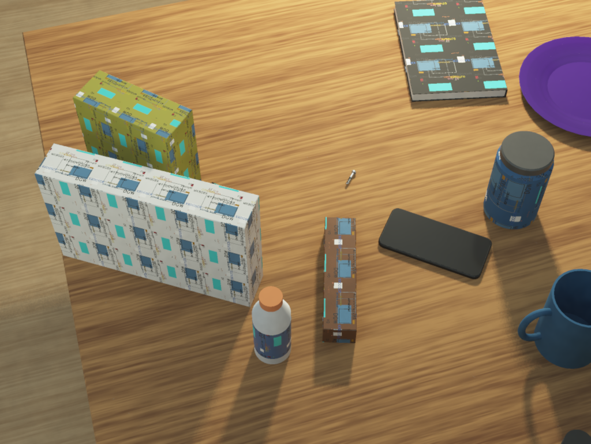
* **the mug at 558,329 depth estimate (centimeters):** 118
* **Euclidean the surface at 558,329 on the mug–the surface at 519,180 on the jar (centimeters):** 22
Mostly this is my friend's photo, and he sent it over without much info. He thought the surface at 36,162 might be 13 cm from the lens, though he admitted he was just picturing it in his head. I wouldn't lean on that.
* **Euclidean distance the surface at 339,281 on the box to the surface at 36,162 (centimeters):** 121
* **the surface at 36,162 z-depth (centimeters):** 224
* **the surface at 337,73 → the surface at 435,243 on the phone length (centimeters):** 39
